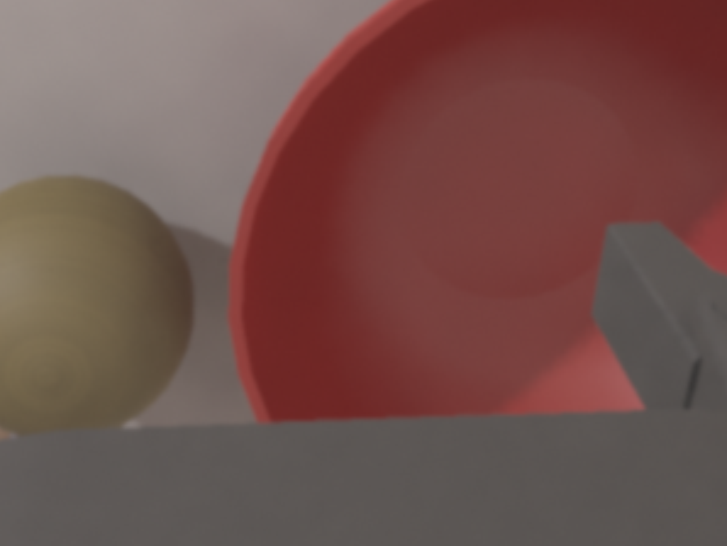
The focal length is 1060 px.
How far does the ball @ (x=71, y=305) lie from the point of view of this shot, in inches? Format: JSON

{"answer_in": 9.2}

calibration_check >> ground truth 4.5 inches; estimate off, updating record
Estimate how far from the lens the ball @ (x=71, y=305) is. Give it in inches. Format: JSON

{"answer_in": 4.5}

